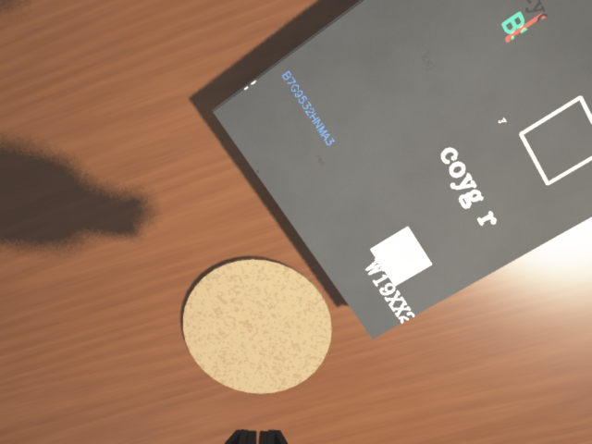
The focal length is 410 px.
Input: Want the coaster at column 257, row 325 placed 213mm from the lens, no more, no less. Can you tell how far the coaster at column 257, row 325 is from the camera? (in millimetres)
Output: 249 mm
